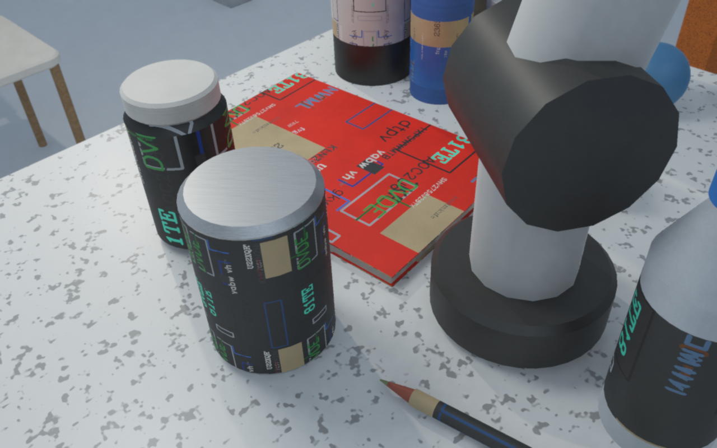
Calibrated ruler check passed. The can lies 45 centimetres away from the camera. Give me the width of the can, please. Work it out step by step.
Distance from the camera = 45.0 cm (your figure)
Edges: (196, 278), (329, 242)
Size in pixels = sqrt((329 - 196)^2 + (278 - 242)^2) = 138 px
Focal length ≈ 670 px
True size = distance from the camera * size in pixels / focal length = 45.0 * 138 / 670 = 9.3 cm
